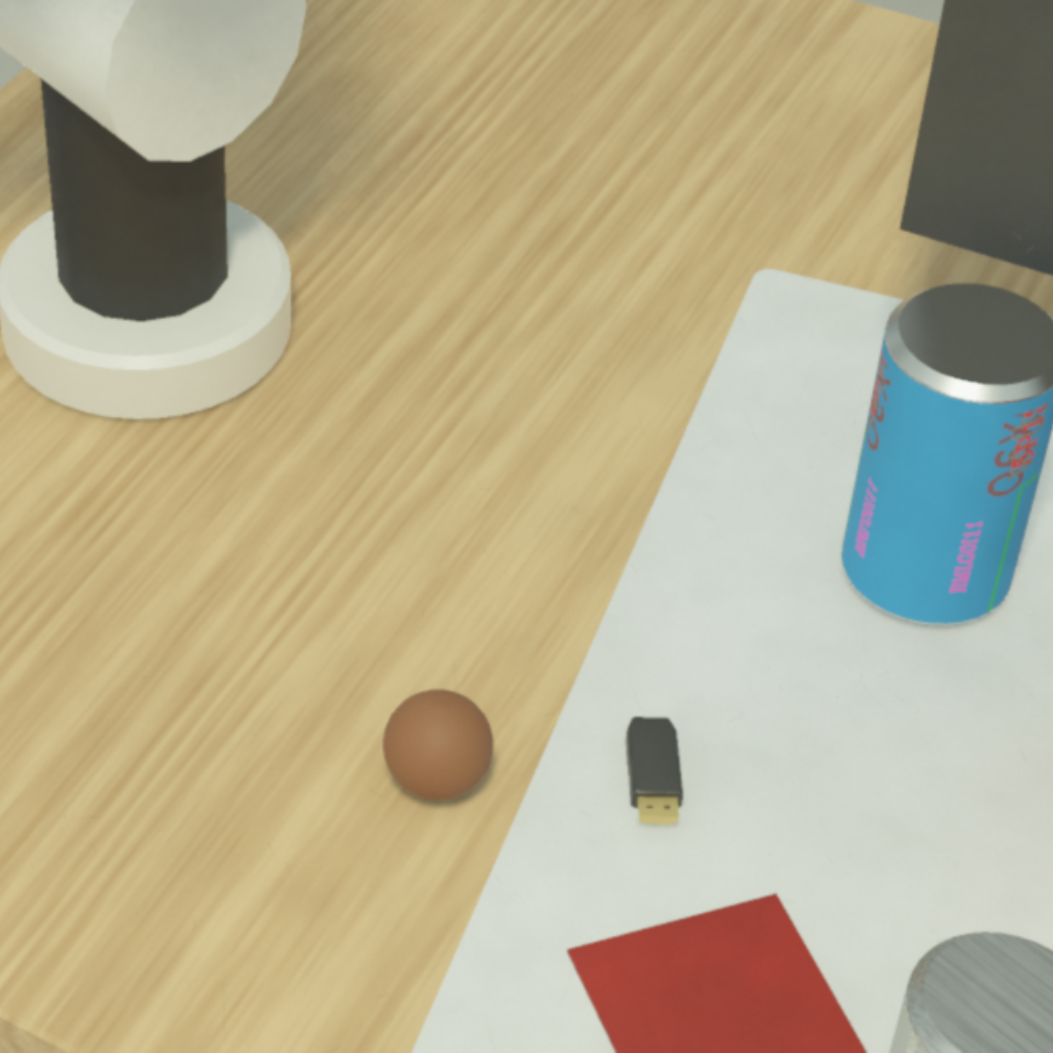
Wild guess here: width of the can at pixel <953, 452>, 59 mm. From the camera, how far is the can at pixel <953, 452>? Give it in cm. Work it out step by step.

Real size ≈ 6.5 cm
Opposite edges: (864, 431), (1039, 475)
Size in pixels = sqrt((1039 - 864)^2 + (475 - 431)^2) = 180 px
Focal length ≈ 2520 px
Distance from the camera = focal length * real size / size in pixels = 2520 * 6.5 / 180 = 91.0 cm
